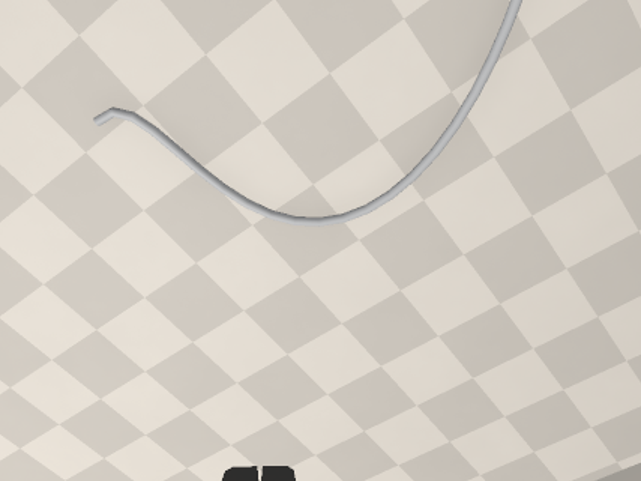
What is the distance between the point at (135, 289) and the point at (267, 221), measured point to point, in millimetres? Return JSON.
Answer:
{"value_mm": 120}
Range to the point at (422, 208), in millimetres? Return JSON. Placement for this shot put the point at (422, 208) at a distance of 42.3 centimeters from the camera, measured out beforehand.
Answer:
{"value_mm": 423}
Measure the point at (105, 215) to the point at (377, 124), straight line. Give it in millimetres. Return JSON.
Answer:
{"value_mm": 202}
